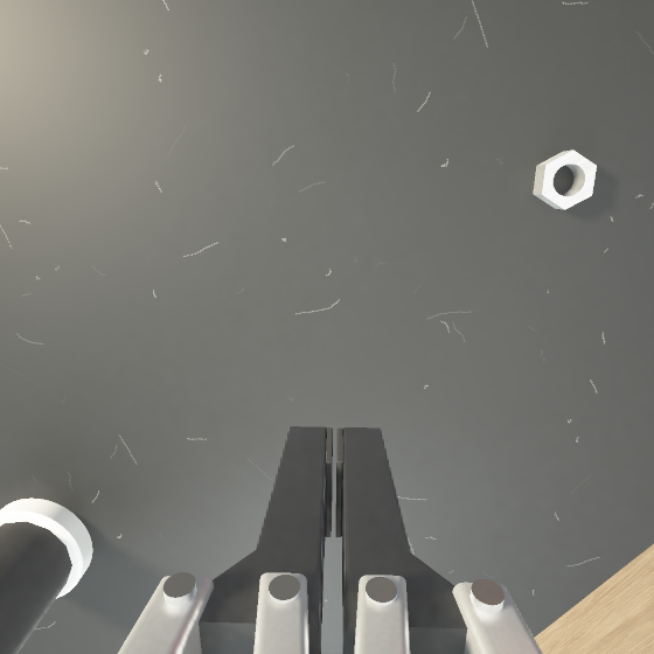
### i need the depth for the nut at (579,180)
33 centimetres

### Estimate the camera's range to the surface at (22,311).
38 centimetres

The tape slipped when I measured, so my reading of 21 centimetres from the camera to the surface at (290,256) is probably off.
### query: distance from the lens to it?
36 centimetres

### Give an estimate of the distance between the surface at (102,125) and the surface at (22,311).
15 centimetres

